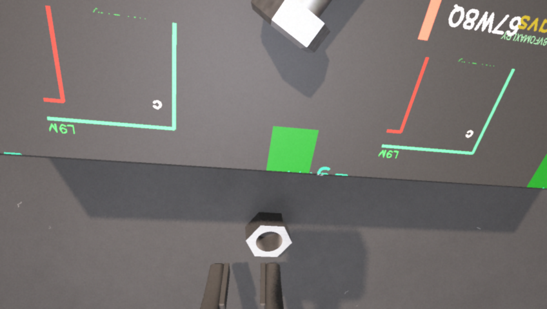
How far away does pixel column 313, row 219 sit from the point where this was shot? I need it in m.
0.165 m.

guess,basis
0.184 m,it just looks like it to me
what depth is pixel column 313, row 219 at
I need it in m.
0.165 m.

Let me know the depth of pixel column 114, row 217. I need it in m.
0.151 m.

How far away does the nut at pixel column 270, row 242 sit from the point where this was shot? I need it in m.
0.164 m.

